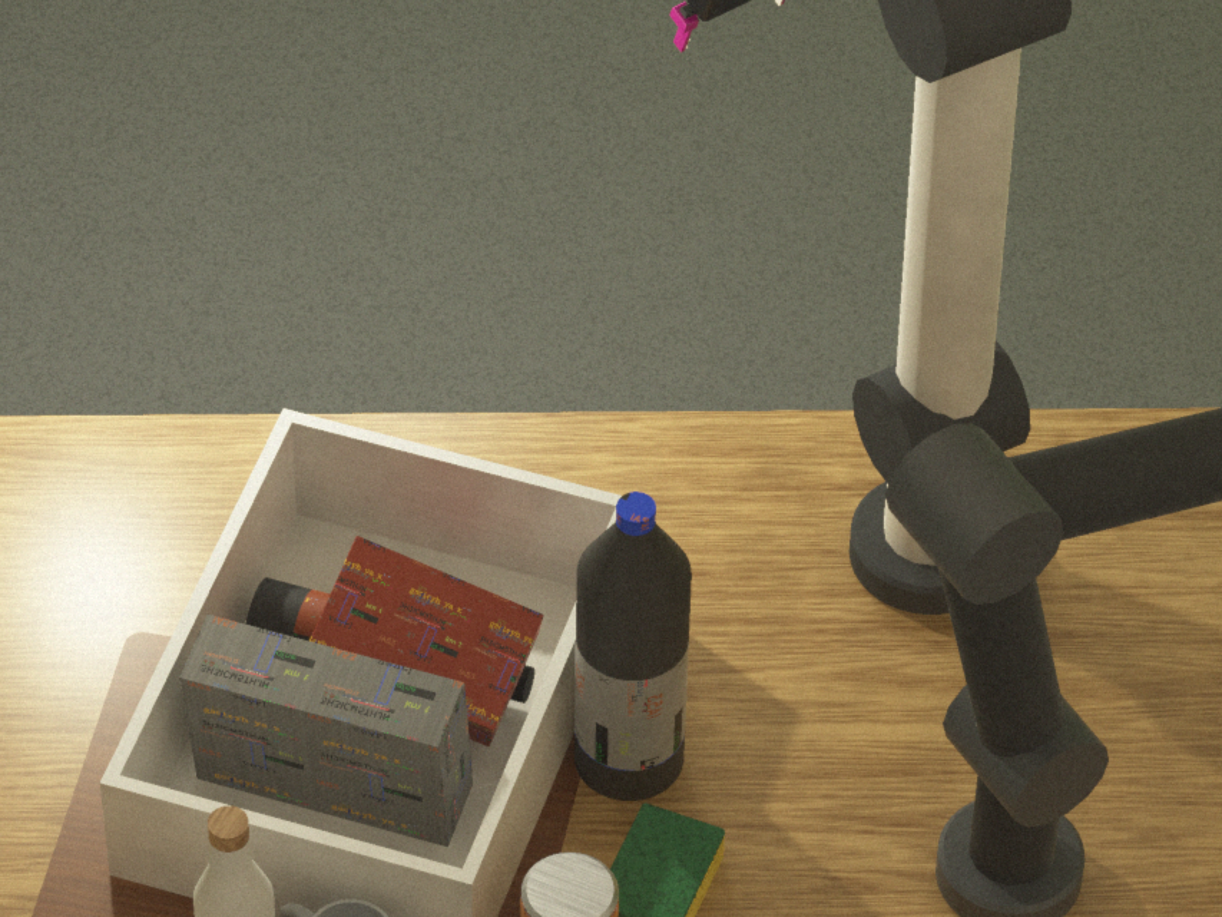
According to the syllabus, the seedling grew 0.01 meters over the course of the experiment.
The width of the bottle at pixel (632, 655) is 0.09 meters.
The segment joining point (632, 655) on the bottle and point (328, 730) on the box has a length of 0.24 meters.
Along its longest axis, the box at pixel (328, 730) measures 0.23 meters.
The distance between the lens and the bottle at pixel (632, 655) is 3.81 meters.
